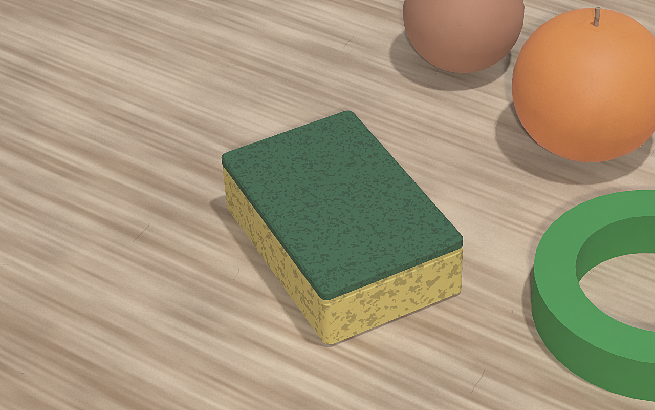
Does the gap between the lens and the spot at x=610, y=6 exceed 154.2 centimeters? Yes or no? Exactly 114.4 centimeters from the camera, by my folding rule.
No.
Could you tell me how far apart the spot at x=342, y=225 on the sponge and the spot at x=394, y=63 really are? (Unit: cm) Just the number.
23.6
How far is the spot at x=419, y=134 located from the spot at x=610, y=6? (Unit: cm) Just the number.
21.5
